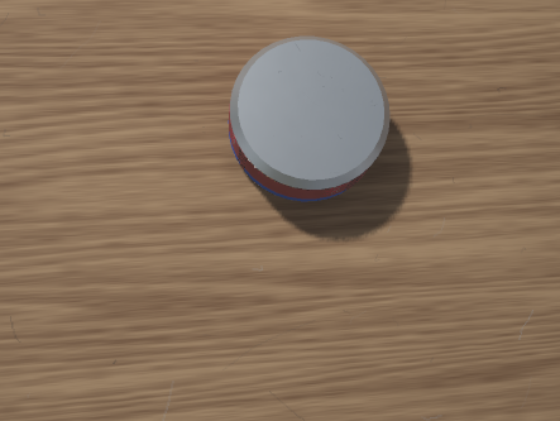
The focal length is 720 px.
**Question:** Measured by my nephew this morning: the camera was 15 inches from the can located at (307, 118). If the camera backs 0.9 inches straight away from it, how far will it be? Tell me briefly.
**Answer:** That comes to 15.9 inches.

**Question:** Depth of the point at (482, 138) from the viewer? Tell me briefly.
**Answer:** It's 16.8 inches away.

